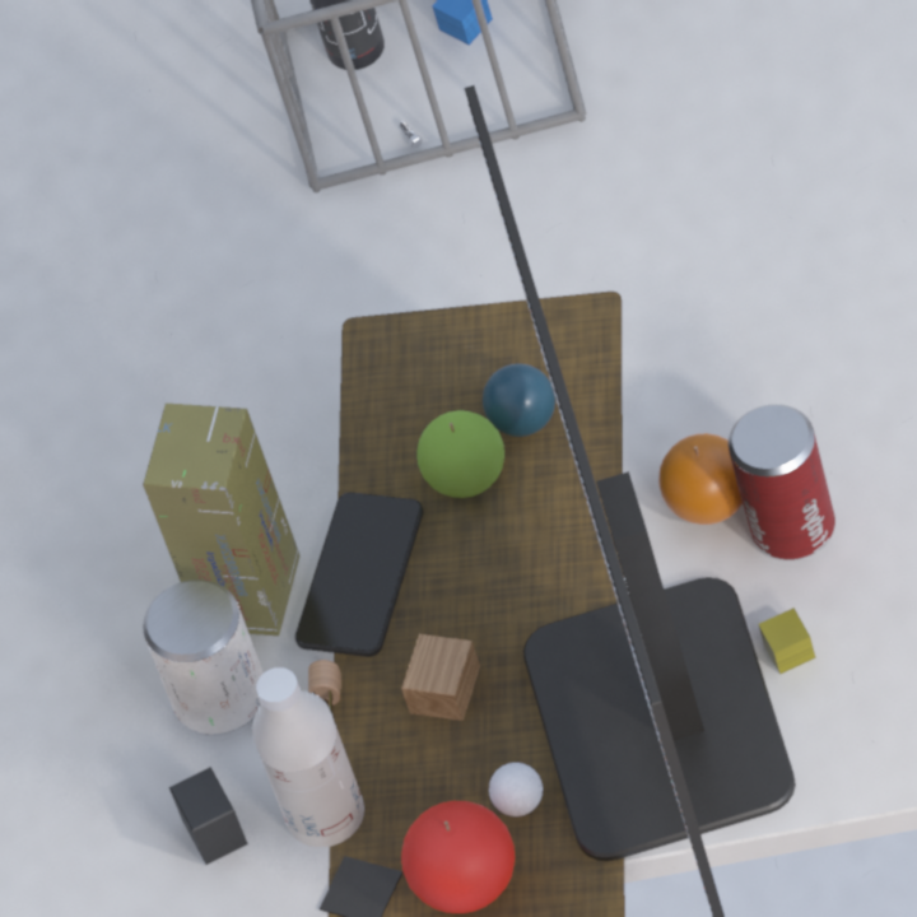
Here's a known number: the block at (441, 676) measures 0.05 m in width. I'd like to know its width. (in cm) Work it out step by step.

True span: about 5.0 cm (as stated)
Answer: 5.0 cm
